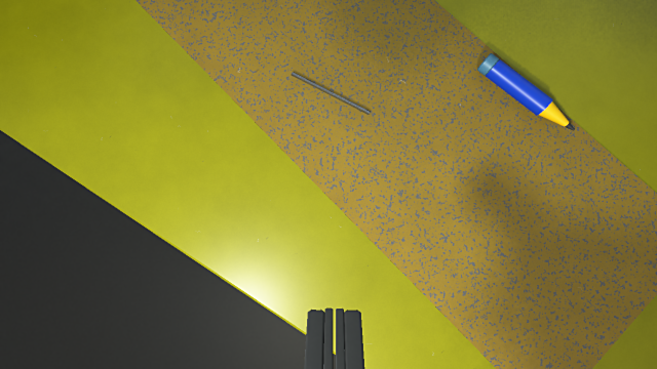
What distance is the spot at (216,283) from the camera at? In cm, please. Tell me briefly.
It's roughly 99.1 centimeters from the lens.

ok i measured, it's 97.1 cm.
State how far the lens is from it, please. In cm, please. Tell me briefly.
The depth is 97.1 centimeters.

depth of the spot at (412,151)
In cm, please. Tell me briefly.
Depth: 32.1 centimeters.

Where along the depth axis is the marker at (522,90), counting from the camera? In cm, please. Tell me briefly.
That's 31.2 centimeters.

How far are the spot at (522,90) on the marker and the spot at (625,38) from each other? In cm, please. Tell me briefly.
I get 12.6 centimeters.

